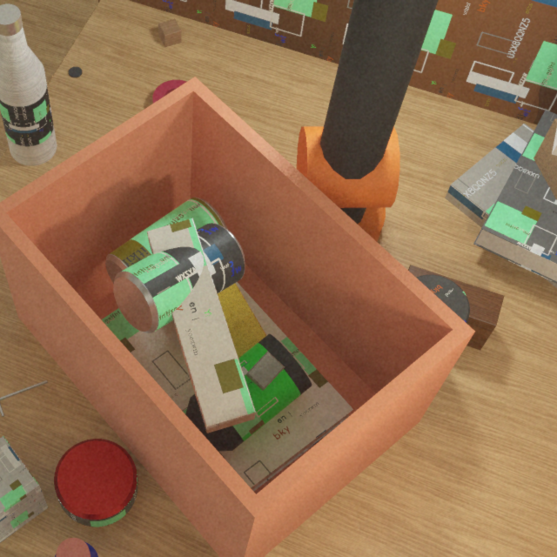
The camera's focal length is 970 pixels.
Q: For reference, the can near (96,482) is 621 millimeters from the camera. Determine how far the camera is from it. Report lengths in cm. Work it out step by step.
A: Distance from the camera: about 62.1 cm (given)
There's nothing to calculate: the depth is 62.1 cm.
